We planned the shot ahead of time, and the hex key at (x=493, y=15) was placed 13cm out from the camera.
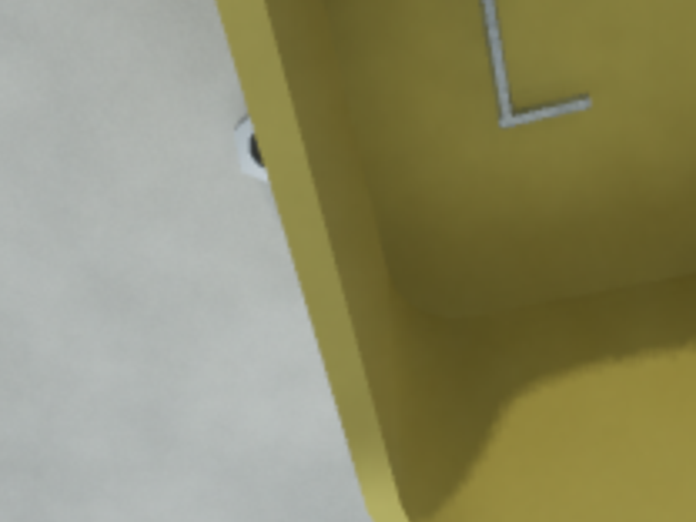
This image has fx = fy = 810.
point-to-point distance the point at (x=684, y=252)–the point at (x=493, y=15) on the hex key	5.8cm
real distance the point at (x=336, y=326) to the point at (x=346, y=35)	6.6cm
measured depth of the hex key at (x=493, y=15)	13cm
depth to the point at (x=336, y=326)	8.5cm
